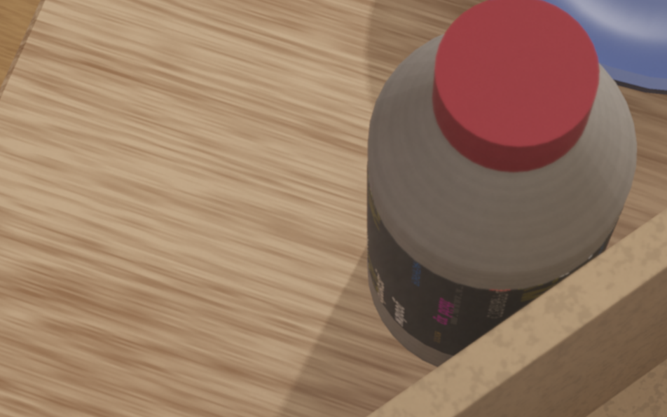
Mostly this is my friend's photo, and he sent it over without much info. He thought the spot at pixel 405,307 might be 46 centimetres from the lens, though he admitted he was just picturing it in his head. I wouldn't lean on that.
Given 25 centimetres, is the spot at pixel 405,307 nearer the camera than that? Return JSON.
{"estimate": false}

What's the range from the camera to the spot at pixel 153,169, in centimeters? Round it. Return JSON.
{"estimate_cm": 43}

